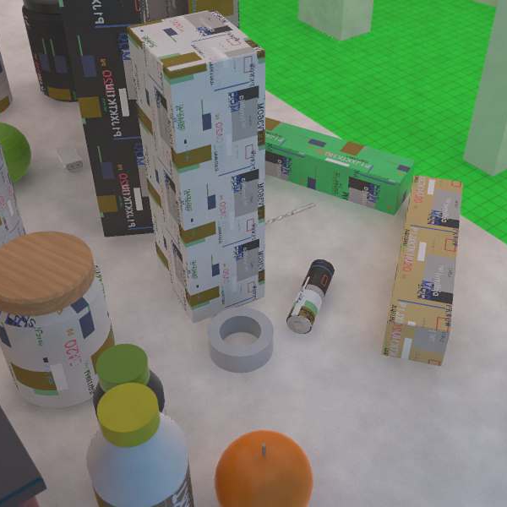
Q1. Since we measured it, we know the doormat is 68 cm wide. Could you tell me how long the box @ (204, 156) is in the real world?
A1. Around 23 cm.

